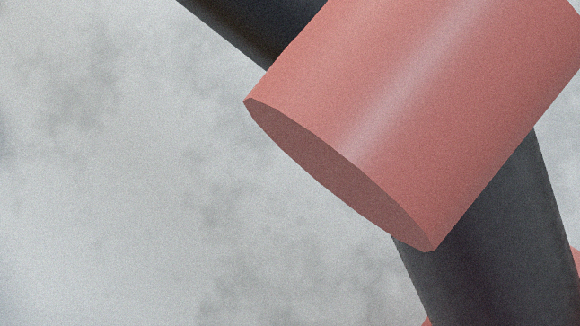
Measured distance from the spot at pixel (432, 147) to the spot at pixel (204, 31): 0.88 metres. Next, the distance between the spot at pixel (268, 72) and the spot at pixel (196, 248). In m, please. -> Roughly 0.8 metres
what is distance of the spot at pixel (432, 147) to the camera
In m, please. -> Roughly 1.98 metres
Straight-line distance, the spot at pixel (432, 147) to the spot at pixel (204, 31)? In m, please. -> 0.88 metres
